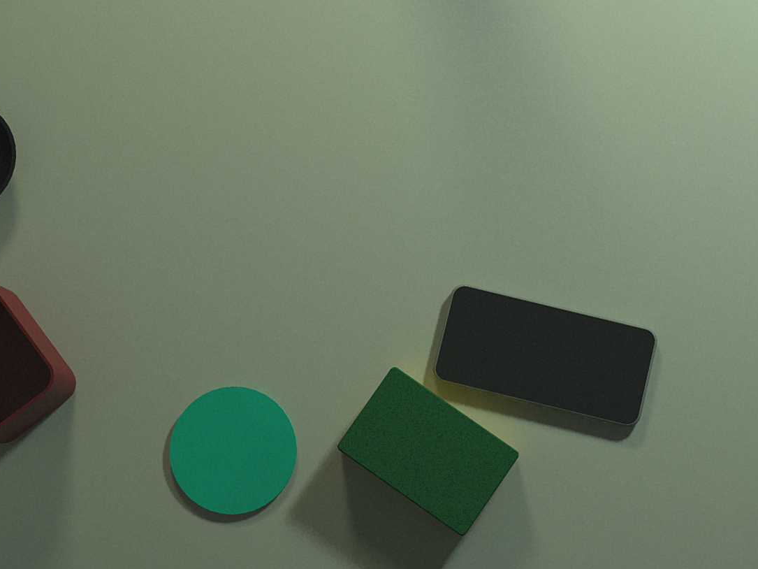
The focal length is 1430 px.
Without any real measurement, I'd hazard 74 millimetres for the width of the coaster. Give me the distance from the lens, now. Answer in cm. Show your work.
Actual span ≈ 8.9 cm
Endpoints: (170, 450), (296, 450)
Apparent span = 296 - 170 = 126 px
Depth = focal length × actual span / apparent span = 1430 × 8.9 / 126 = 101.0 cm
